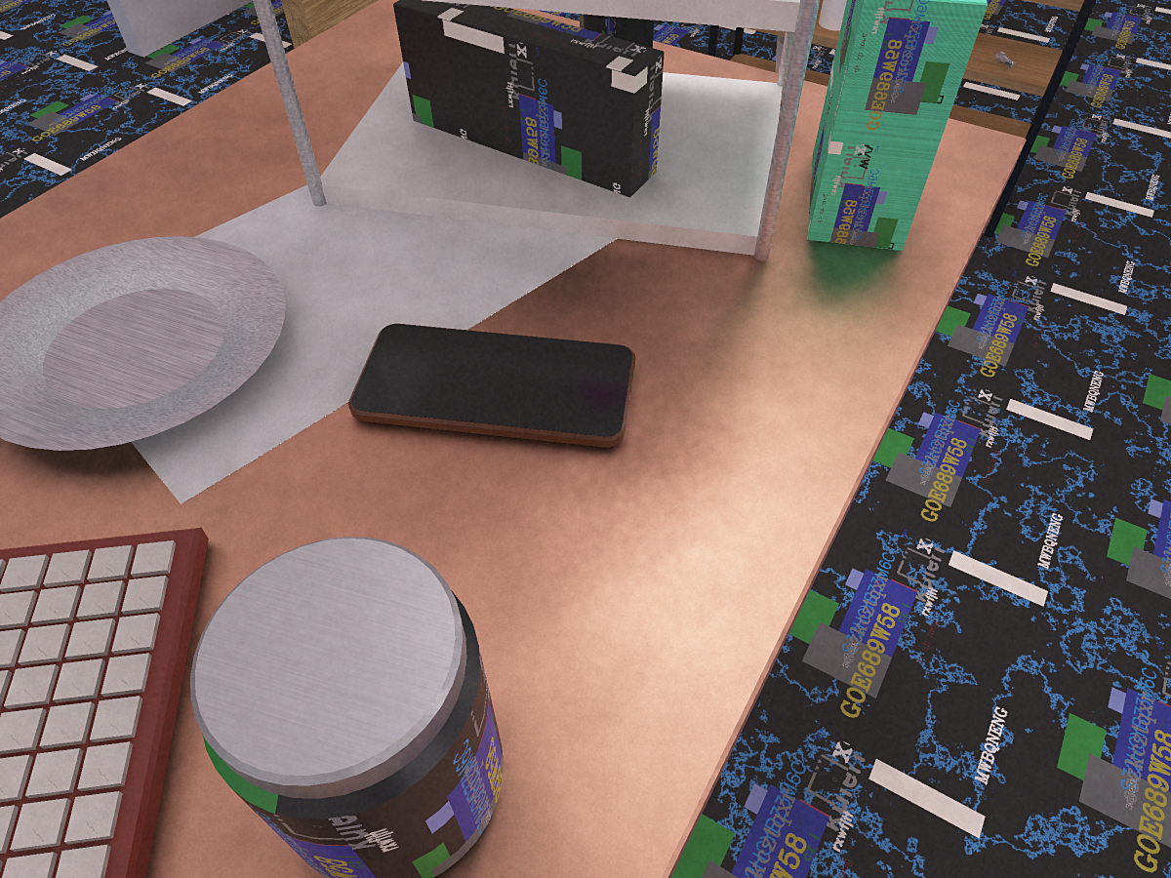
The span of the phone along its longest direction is 15.1 cm.
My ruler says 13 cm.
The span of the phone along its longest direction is 13 cm.
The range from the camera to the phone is 40.1 cm.
